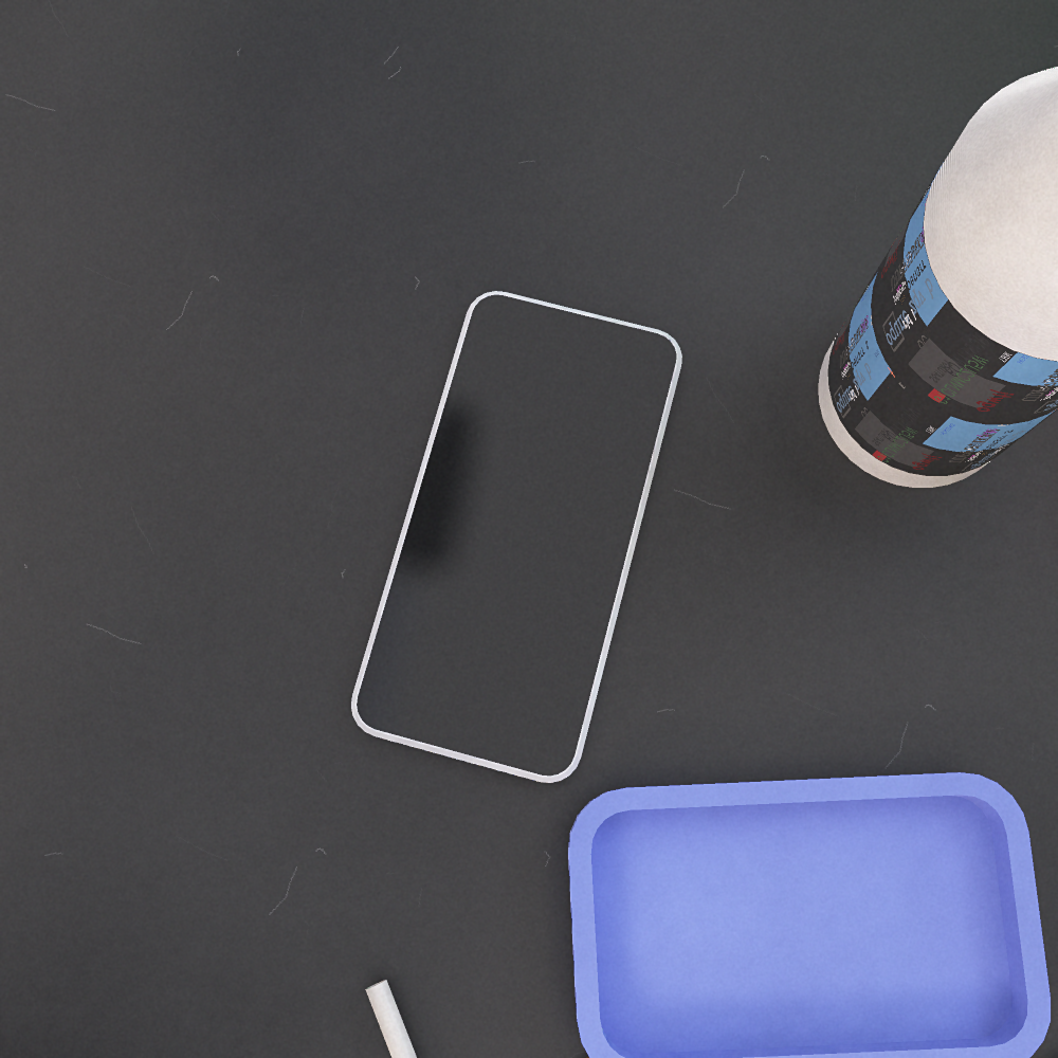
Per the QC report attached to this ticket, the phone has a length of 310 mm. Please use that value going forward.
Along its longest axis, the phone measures 310 mm.
